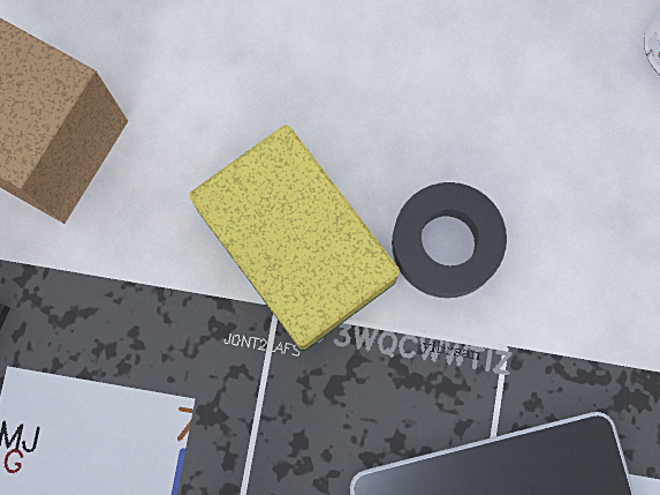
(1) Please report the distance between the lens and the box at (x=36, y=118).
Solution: The box at (x=36, y=118) sits about 21.3 inches away.
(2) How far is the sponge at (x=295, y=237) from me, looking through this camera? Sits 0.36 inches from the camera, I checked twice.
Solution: About 23 inches, going by the photo. Is 0.36 inches a typo?
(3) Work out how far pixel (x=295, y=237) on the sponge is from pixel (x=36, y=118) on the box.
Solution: The distance is about 5.8 inches.
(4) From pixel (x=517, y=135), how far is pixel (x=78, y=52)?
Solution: It's about 10.4 inches.
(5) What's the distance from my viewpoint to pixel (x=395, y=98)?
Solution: 25 inches.
